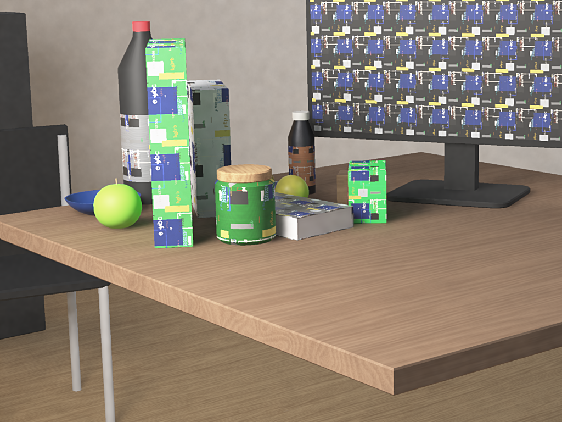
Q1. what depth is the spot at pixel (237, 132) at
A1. 5.68 m

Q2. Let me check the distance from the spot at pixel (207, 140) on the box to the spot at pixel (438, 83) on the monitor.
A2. 0.42 m

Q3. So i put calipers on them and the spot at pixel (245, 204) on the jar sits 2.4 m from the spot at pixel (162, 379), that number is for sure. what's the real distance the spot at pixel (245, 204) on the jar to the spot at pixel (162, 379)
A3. 2.4 m

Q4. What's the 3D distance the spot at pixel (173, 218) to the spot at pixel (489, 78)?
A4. 0.62 m

